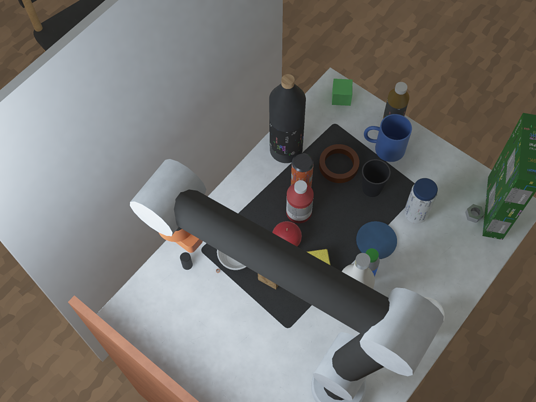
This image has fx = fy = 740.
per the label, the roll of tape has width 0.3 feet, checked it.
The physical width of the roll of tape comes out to 0.3 feet.
